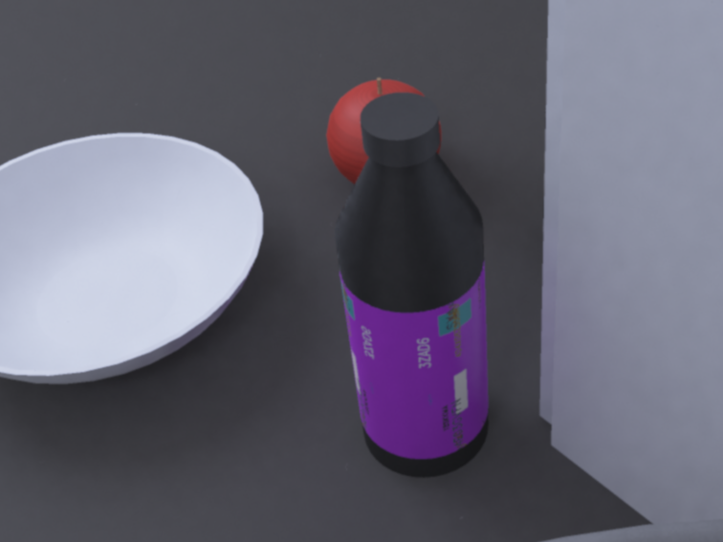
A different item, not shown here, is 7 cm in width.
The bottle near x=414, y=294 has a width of 5.9 cm.
